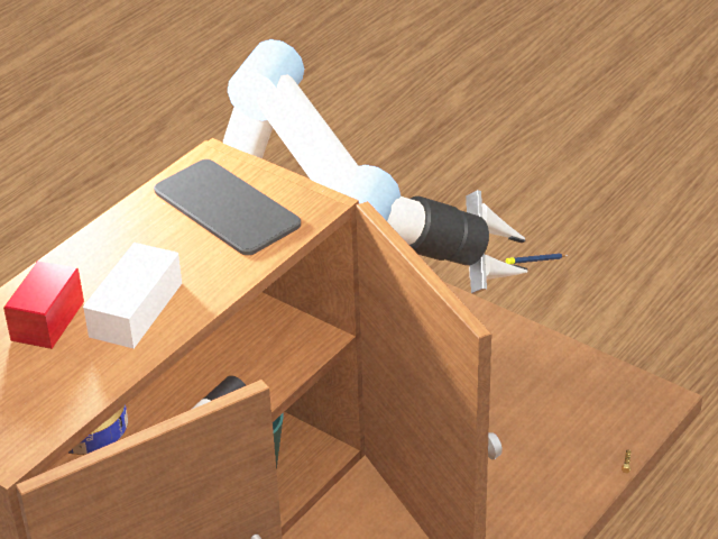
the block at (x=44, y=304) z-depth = 1.47 meters
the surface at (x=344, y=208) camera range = 1.65 meters
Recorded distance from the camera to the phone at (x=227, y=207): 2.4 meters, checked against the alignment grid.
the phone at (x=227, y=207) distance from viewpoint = 2.4 meters
